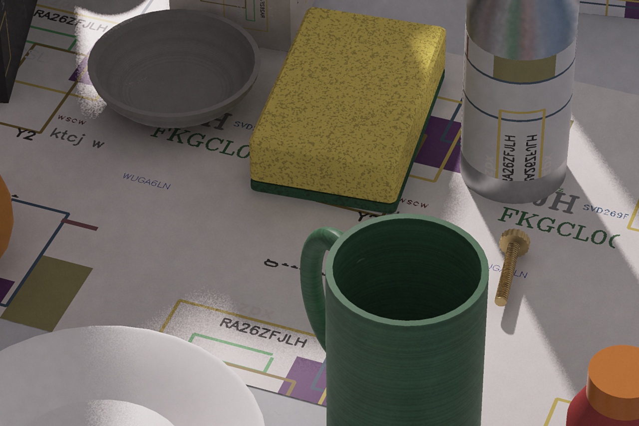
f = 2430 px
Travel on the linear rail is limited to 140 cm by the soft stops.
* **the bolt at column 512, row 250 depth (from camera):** 115.3 cm.
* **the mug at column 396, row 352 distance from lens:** 98.4 cm.
